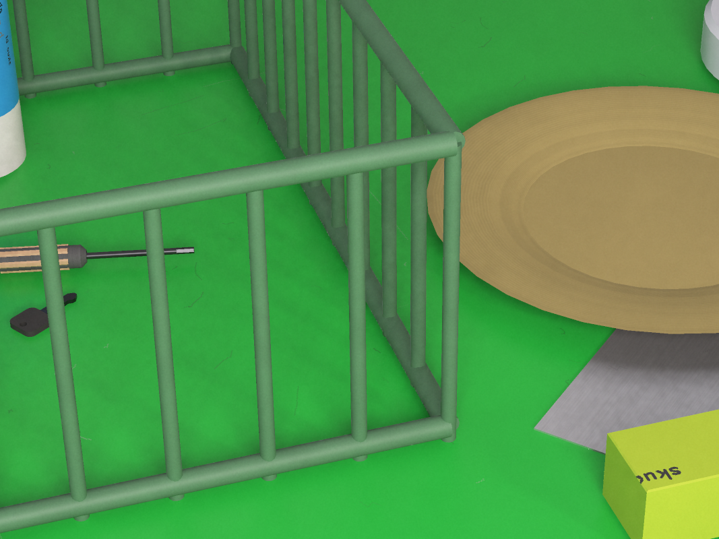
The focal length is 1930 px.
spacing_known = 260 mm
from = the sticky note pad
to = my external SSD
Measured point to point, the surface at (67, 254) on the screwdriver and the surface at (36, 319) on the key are 52 mm apart.
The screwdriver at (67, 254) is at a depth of 1079 mm.
